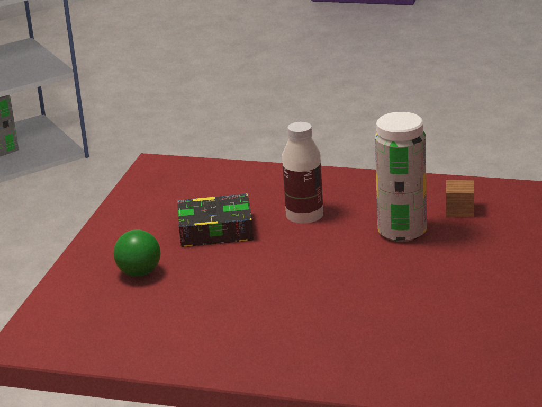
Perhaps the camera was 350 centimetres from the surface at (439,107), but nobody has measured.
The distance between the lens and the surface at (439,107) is 378 centimetres.
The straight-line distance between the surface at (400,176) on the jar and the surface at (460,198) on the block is 12 centimetres.
